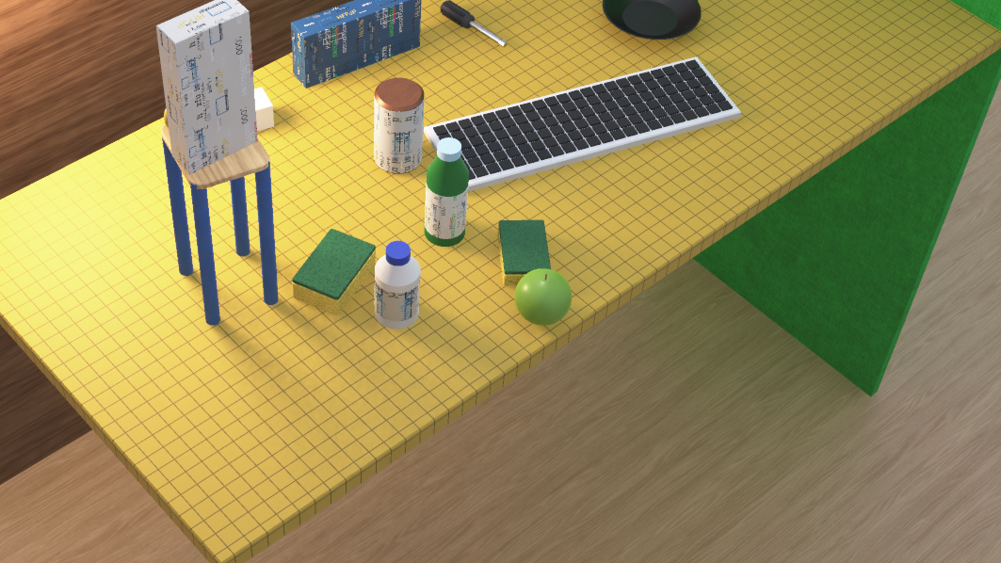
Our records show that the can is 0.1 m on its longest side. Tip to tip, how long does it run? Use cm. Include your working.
Actual span = 10.0 cm, as given
So the length is 10.0 cm.
